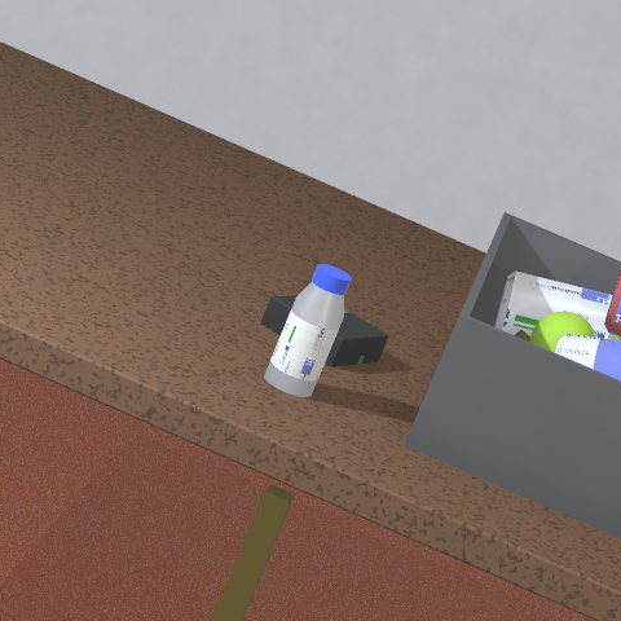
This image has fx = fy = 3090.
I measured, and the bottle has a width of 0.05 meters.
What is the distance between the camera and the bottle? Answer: 3.06 meters.
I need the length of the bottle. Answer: 0.13 meters.
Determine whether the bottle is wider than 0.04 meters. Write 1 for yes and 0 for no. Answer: 1
